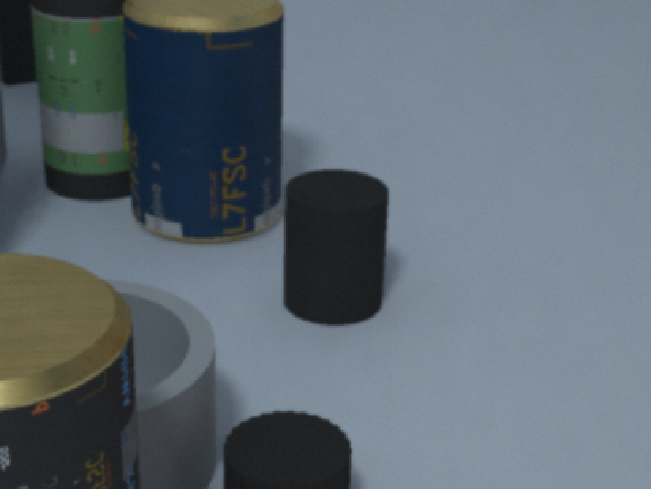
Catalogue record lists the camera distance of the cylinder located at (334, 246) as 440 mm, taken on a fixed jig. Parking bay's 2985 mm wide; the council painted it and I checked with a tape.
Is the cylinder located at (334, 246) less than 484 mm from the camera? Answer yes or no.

yes

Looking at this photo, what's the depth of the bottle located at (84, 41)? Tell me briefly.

The camera is 512 mm from the bottle located at (84, 41).

